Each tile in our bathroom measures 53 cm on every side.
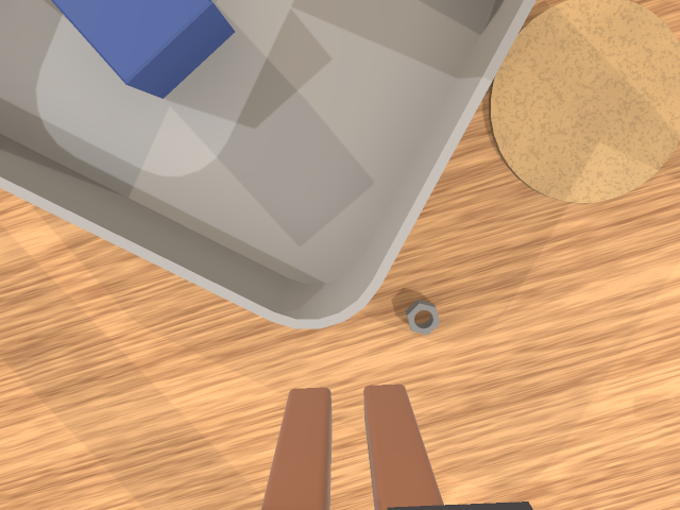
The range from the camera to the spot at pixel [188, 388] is 30 cm.
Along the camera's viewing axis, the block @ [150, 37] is 22 cm out.
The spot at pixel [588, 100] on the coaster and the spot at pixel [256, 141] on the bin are 17 cm apart.
